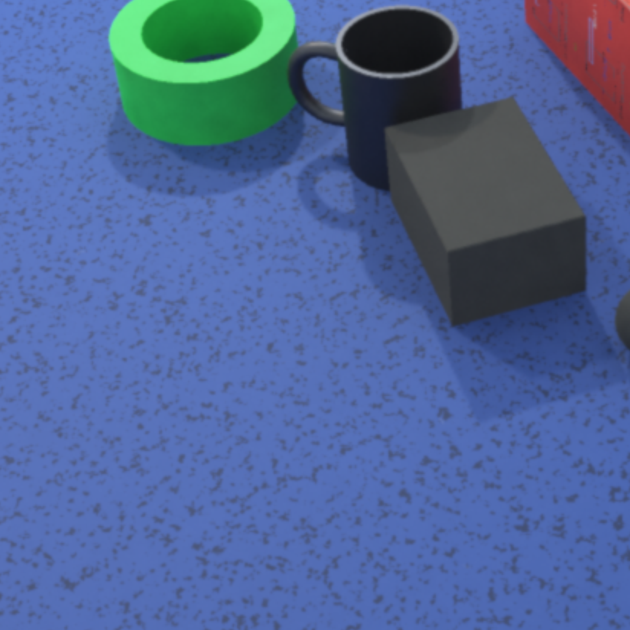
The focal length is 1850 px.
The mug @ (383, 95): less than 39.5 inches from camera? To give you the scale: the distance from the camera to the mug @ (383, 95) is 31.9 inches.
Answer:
yes
